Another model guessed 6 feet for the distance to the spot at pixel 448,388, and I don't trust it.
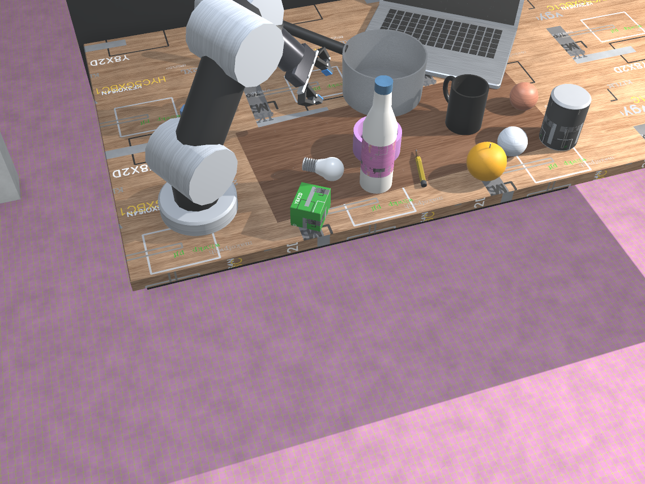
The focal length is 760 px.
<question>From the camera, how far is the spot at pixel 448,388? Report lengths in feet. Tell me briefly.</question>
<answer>I'd say 7 feet.</answer>
